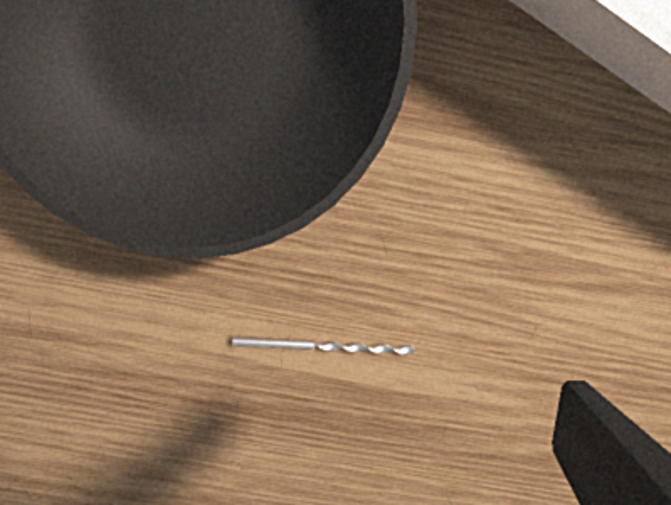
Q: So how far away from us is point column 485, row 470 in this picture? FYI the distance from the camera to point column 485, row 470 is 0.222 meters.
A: The camera is 0.222 meters from point column 485, row 470.
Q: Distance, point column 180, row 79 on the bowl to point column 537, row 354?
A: It comes to 0.146 meters.
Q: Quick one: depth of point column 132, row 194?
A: Depth: 0.167 meters.
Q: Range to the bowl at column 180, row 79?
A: That's 0.171 meters.
